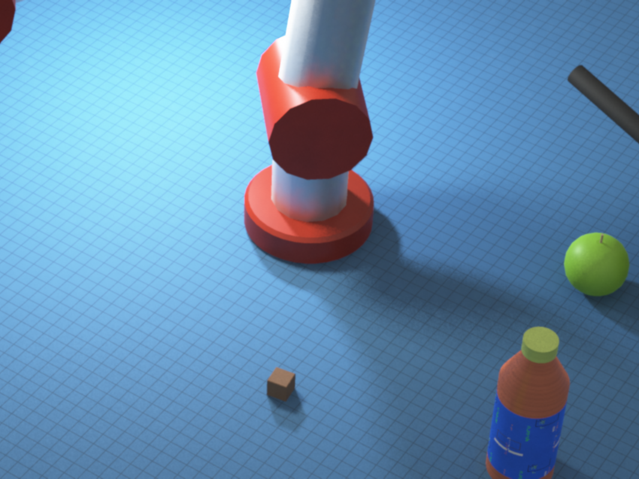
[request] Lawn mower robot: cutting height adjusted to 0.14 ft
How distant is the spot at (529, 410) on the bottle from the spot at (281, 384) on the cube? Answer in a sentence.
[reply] The distance from the spot at (281, 384) on the cube to the spot at (529, 410) on the bottle is 0.8 ft.
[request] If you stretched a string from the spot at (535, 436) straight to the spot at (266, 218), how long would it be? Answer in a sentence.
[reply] Taking depth into account, the spot at (535, 436) and the spot at (266, 218) are 1.3 ft apart.
